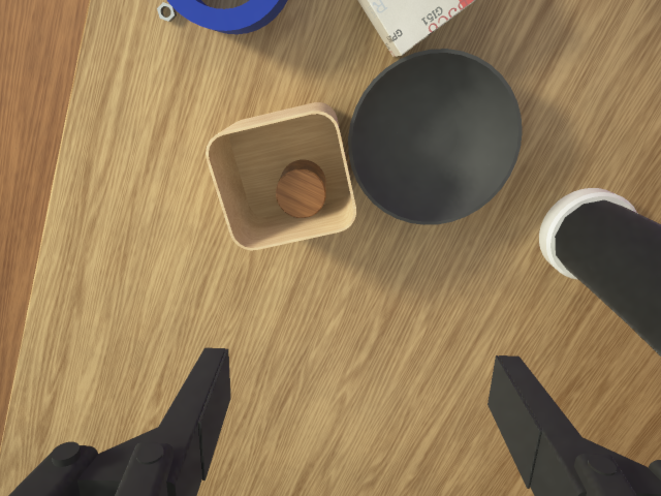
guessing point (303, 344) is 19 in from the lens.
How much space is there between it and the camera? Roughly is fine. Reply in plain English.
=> 21 in or so.
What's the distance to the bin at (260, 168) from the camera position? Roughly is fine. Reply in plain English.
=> The bin at (260, 168) sits about 18 in away.
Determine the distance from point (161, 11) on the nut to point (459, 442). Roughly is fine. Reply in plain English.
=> About 22 in apart.
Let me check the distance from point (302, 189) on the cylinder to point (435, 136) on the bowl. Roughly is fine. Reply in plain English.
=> My estimate is 5 in.
